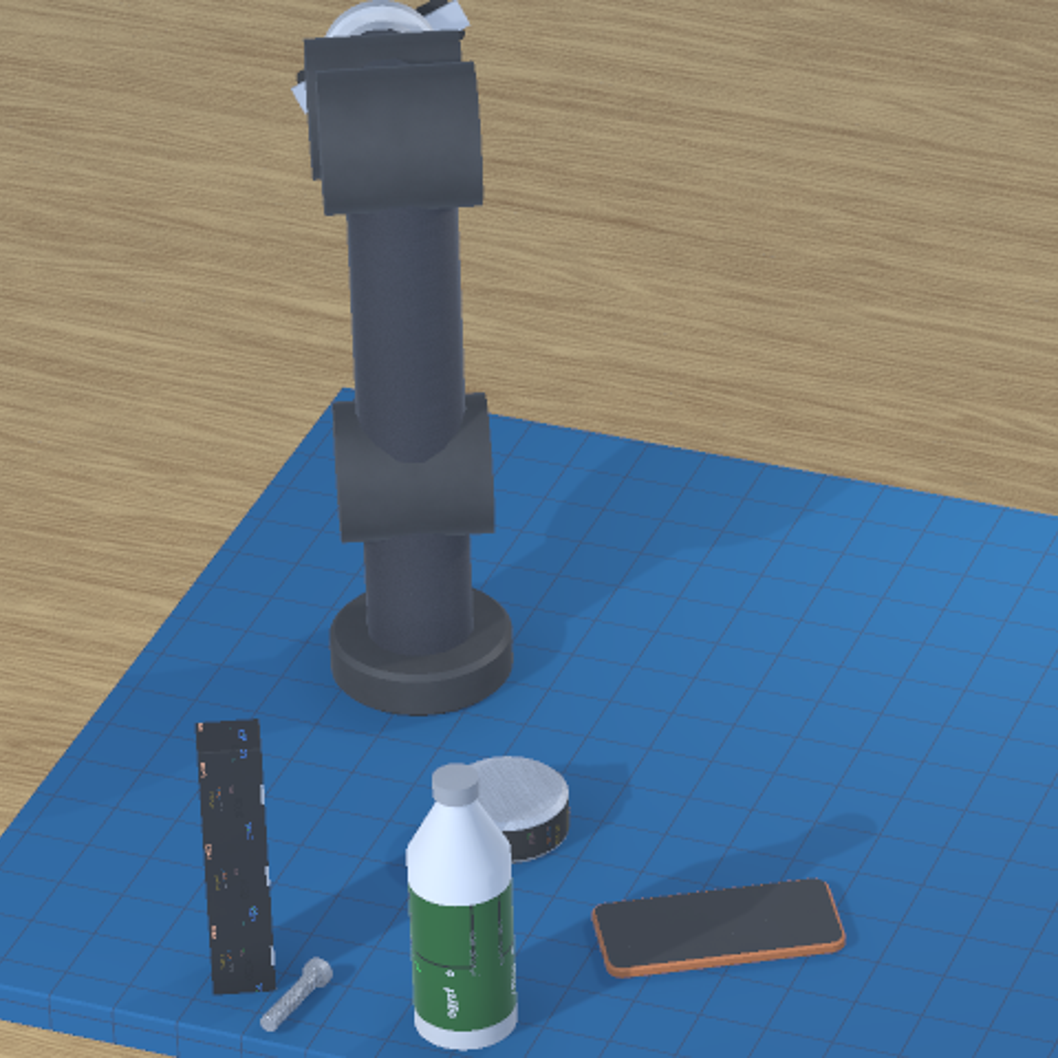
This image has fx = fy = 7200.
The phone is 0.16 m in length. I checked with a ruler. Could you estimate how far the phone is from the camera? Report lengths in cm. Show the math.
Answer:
True size = 16.0 cm (given)
Edges: (600, 942), (836, 913)
Size in the image = √((836 - 600)² + (942 - 913)²) = 238 px
Depth = focal length × true size / size in the image = 7200 × 16.0 / 238 = 484.0 cm
